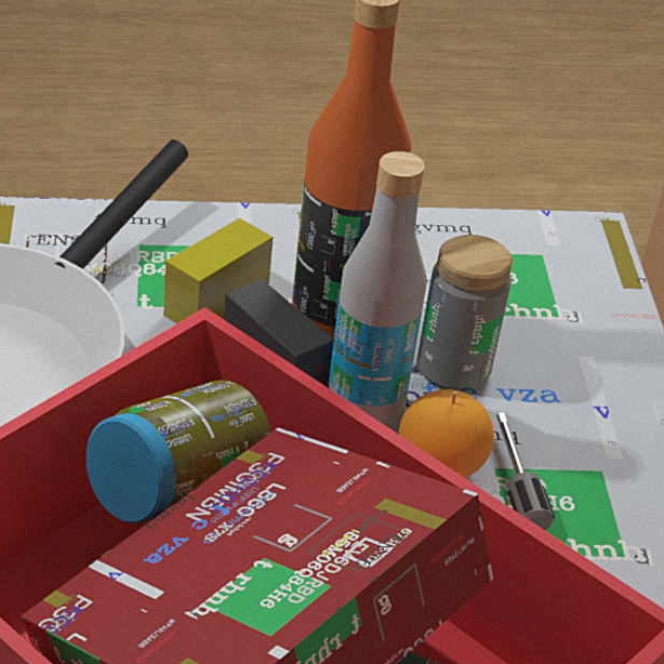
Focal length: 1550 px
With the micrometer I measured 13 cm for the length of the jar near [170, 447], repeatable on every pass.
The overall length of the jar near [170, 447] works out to 13 cm.
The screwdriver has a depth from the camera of 120.1 cm.
